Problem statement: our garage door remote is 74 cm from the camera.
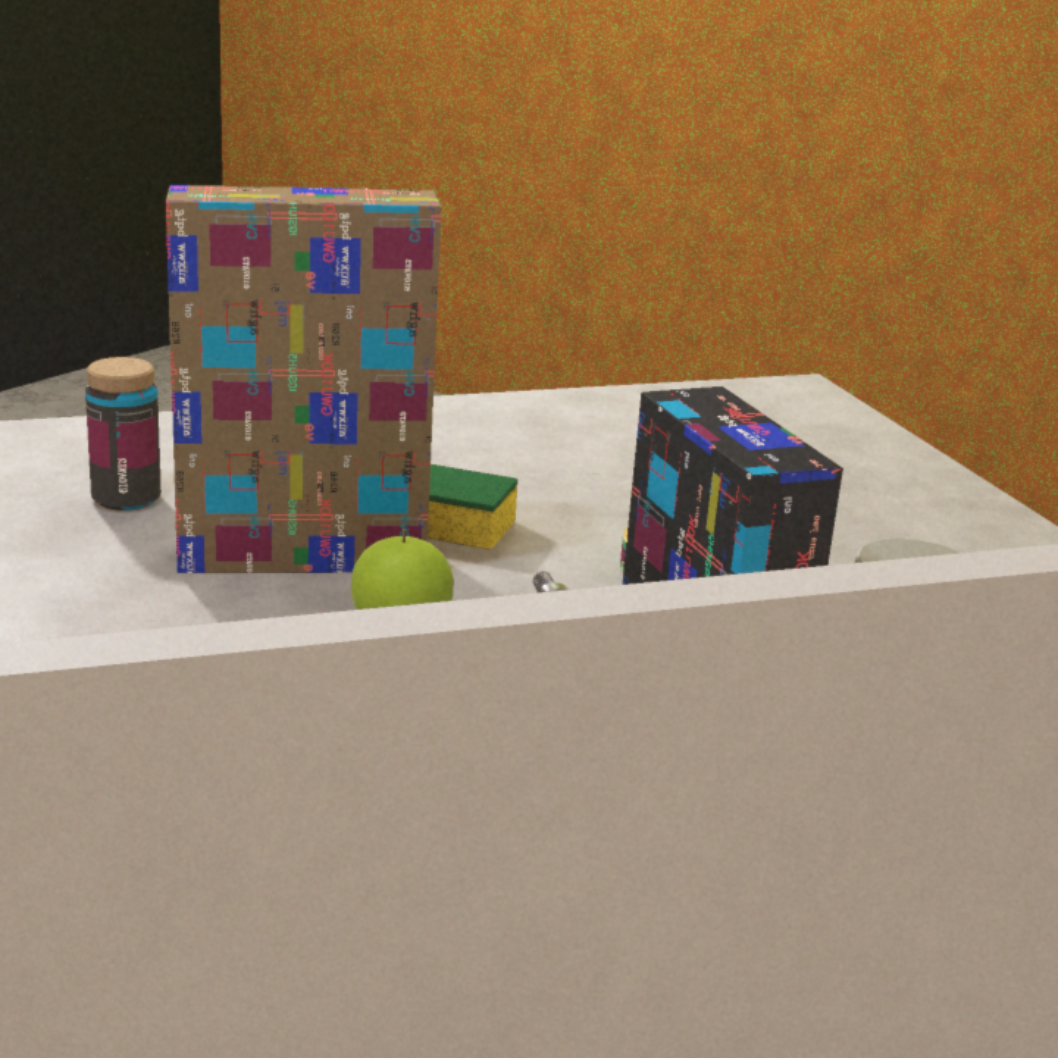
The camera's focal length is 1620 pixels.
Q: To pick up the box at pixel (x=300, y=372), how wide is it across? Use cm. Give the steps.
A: Depth ≈ 124.2 cm
Edges: (172, 379), (434, 379)
Size in the image = 434 − 172 = 262 px
Physical size = depth × size in the image ÷ focal length = 124.2 × 262 ÷ 1620 = 20.1 cm
